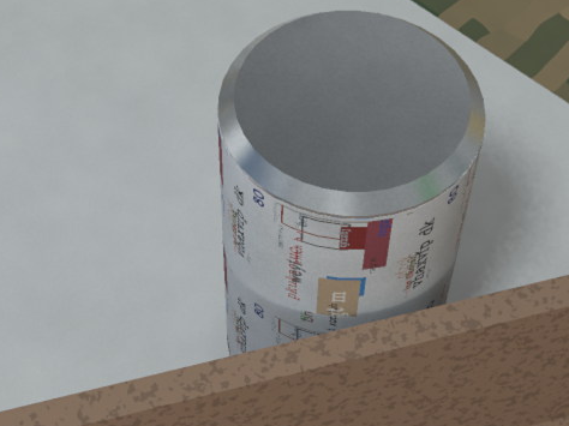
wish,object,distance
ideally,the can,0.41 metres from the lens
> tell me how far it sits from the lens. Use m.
0.297
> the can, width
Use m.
0.063
